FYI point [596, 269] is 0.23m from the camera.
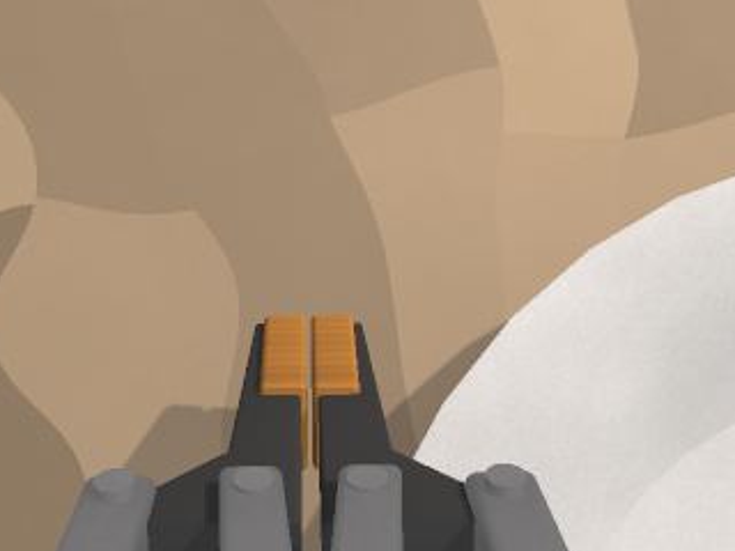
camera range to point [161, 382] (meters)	0.244
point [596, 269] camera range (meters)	0.23
